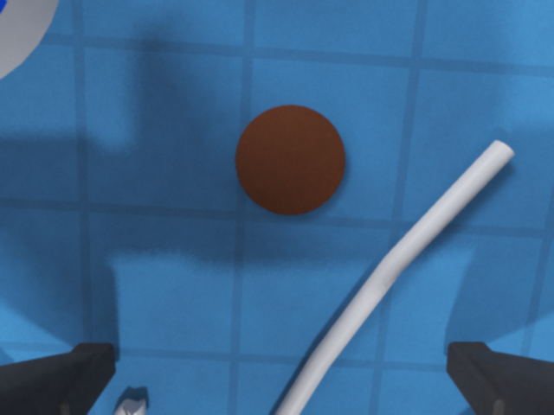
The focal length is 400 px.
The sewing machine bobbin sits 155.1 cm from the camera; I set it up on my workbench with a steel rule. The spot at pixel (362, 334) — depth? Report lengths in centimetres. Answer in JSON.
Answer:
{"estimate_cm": 10.4}
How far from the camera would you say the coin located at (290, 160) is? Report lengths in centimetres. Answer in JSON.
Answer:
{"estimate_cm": 9.3}
